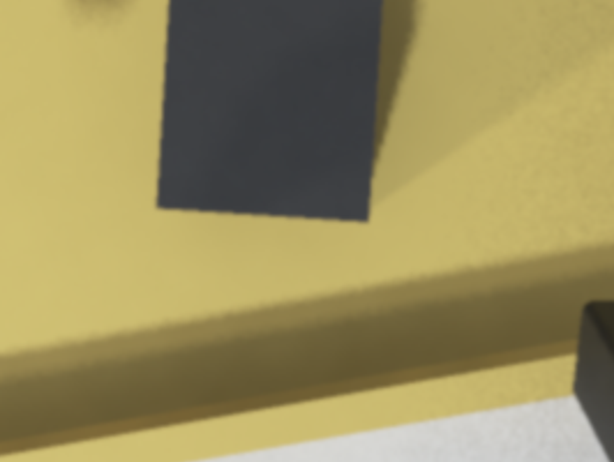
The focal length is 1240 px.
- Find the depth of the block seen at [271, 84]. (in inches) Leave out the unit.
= 6.1
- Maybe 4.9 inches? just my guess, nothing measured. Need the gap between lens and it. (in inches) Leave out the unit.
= 6.1
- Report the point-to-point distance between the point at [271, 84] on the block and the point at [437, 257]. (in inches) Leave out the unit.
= 1.5
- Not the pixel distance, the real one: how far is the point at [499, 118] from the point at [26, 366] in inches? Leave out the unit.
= 3
